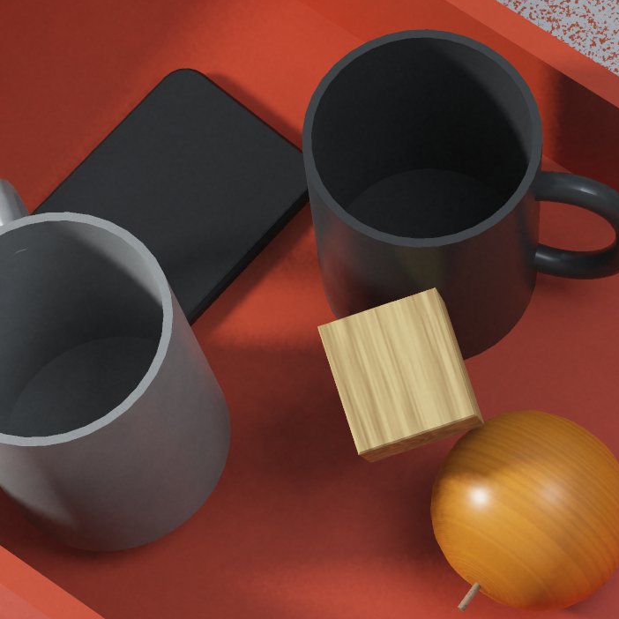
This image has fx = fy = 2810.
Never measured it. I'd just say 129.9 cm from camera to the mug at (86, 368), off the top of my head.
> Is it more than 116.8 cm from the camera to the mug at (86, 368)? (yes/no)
No.
